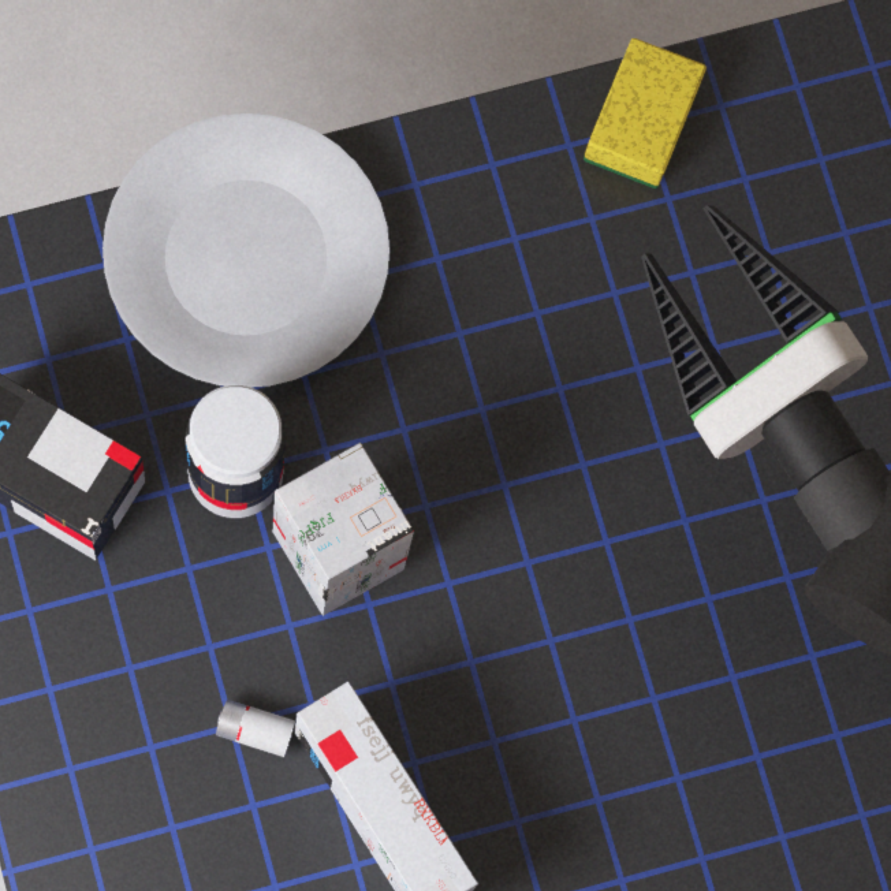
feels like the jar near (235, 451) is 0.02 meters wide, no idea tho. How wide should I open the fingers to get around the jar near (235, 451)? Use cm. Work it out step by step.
Depth ≈ 210.1 cm
Edges: (187, 451), (283, 451)
Size in the image = 283 - 187 = 96 px
Focal length ≈ 3160 px
True size = depth · size in the image / focal length = 210.1 · 96 / 3160 = 6.4 cm
